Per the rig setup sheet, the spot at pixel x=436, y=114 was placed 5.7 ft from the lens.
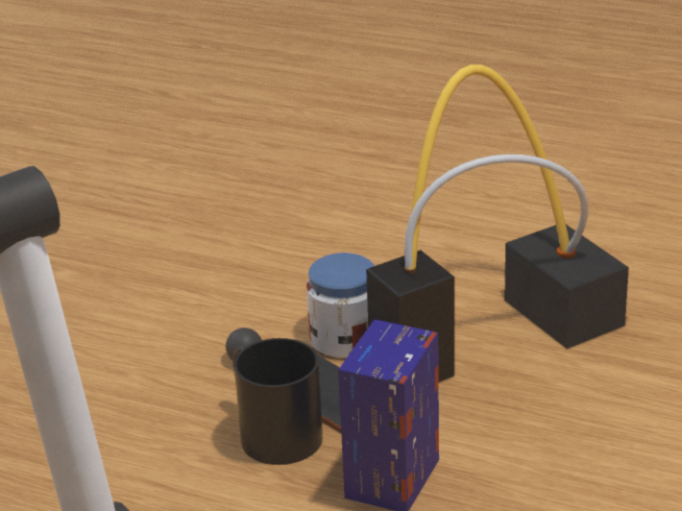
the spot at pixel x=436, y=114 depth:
5.7 ft
